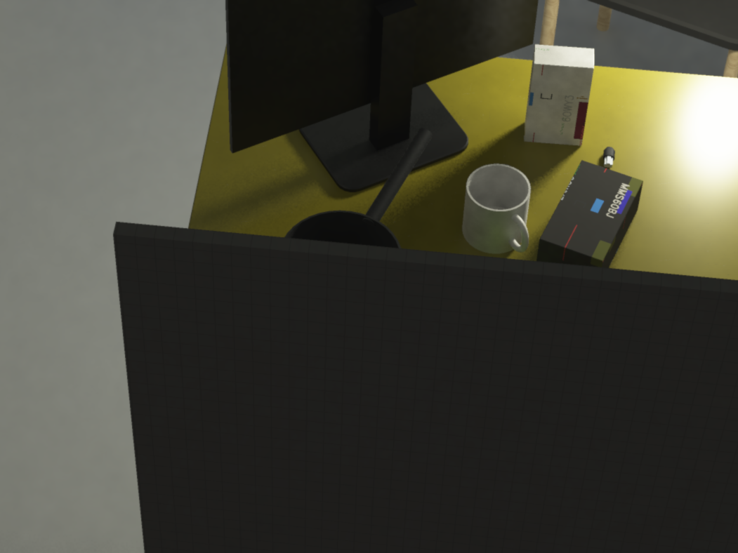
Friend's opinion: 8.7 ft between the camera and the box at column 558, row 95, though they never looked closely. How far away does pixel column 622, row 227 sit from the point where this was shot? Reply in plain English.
The distance from the camera to pixel column 622, row 227 is 9.7 ft.
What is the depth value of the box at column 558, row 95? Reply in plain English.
Relative to the camera, the box at column 558, row 95 sits at a depth of 10 ft.
